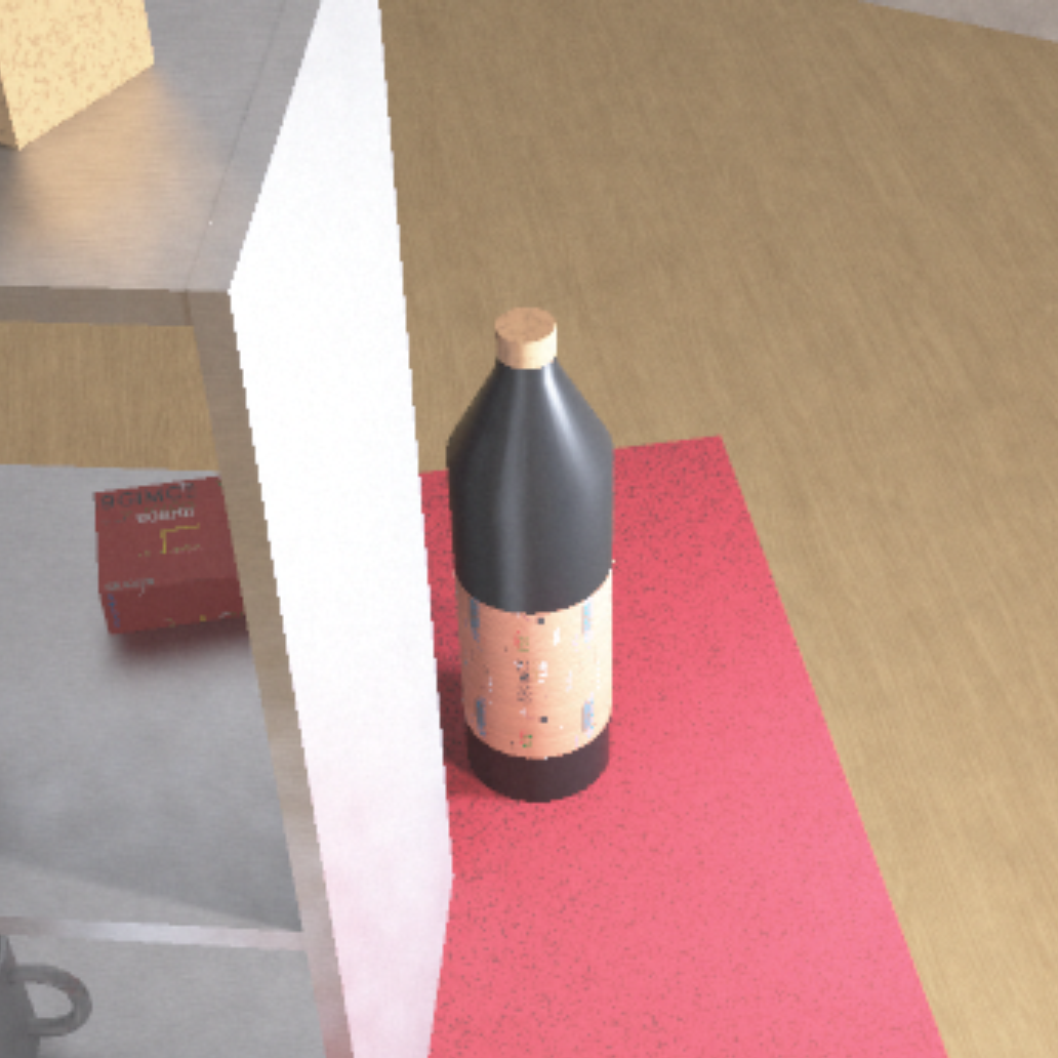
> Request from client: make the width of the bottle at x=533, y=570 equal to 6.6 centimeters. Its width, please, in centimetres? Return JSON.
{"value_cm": 8.4}
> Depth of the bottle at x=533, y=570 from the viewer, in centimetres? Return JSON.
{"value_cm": 103.3}
